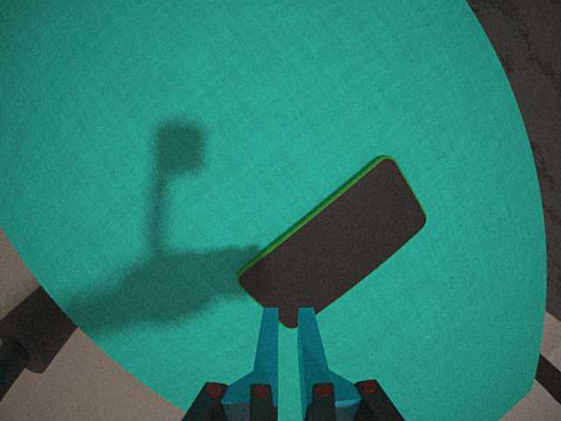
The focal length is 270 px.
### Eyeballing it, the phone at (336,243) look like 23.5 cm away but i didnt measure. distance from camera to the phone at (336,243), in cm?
19.9 centimetres

